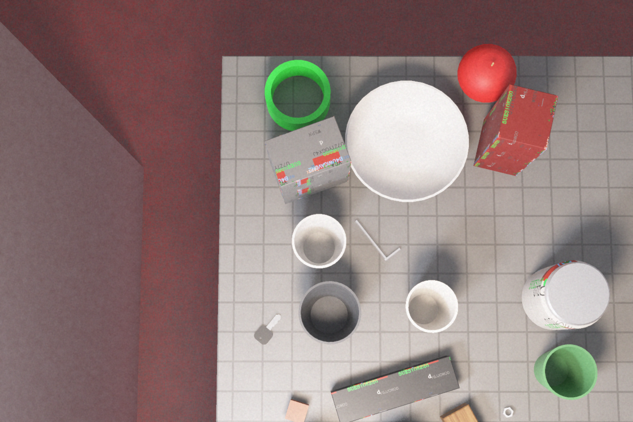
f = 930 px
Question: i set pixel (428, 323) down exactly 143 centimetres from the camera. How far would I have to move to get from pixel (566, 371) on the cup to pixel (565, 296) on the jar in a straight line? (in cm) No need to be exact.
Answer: 18

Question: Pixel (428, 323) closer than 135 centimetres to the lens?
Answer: No.

